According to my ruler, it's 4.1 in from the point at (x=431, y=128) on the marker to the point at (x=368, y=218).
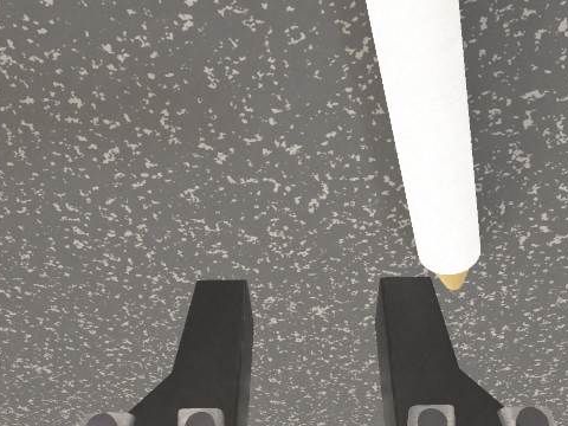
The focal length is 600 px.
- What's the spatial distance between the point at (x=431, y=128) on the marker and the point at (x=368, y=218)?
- 4.1 in
